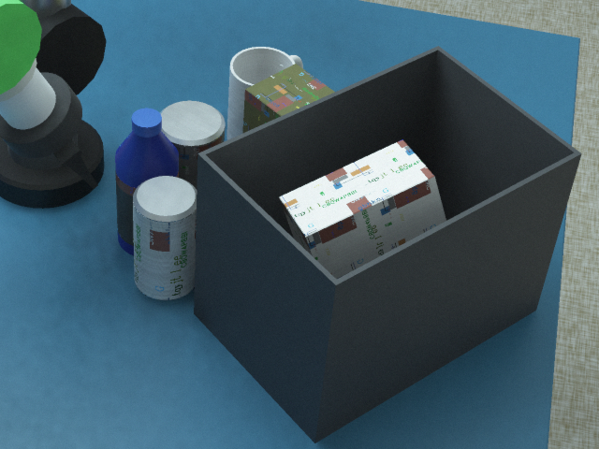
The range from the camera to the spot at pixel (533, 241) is 1.3m.
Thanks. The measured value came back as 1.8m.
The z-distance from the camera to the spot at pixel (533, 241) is 1.8m.
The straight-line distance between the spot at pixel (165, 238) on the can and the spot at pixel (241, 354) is 0.2m.
